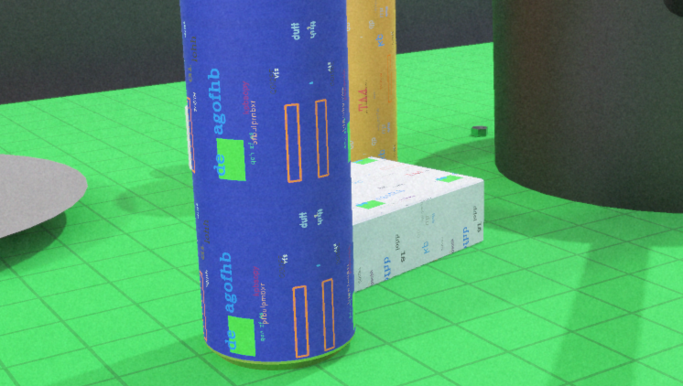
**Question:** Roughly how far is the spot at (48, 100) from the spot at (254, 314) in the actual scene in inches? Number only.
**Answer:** 21.7

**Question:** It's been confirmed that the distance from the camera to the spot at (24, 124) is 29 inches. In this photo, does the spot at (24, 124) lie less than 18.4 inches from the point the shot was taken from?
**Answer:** no

